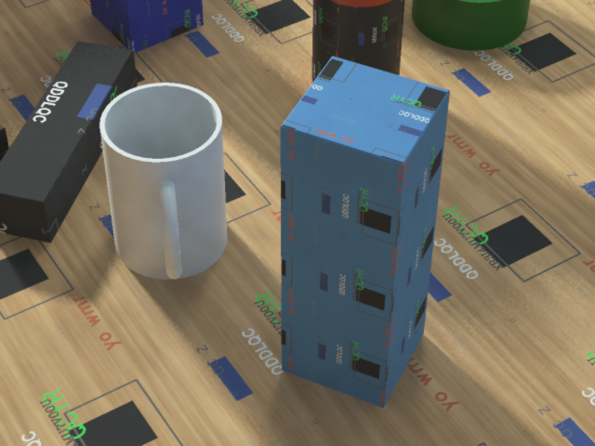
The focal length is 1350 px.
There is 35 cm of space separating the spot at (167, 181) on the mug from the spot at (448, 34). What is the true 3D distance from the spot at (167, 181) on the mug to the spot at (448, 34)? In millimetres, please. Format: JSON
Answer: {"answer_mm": 350}
